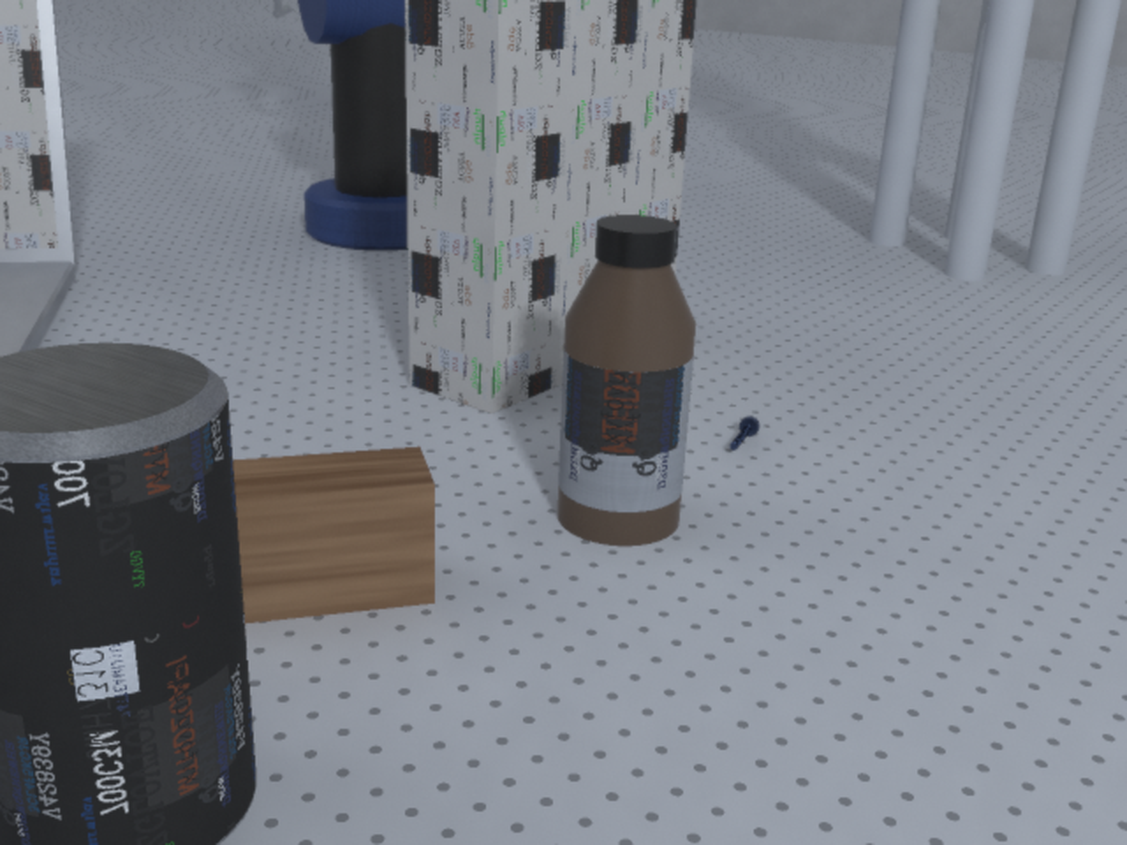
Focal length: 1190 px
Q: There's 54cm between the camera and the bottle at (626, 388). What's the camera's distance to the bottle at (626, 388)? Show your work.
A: Depth = 54.0 cm (your figure)
No estimate is needed, so the answer is 54.0 cm.
